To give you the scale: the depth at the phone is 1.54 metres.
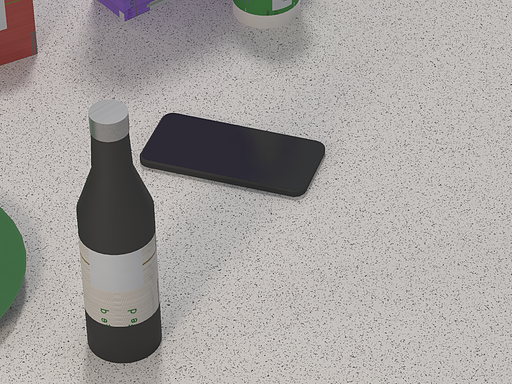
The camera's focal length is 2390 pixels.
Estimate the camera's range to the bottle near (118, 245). 1.34 metres
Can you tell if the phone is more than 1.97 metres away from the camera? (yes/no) no
